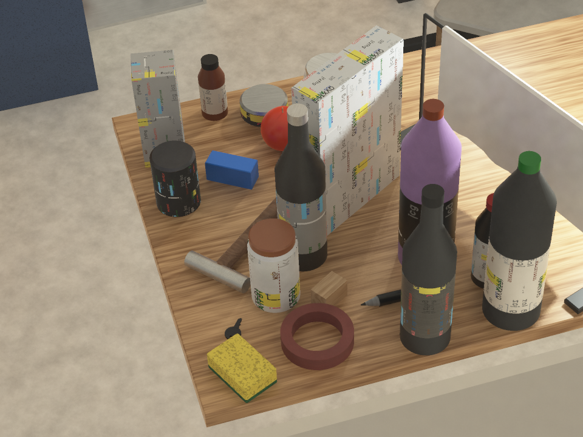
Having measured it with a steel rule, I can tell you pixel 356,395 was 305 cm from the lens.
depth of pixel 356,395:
305 cm.
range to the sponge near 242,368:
189 cm.
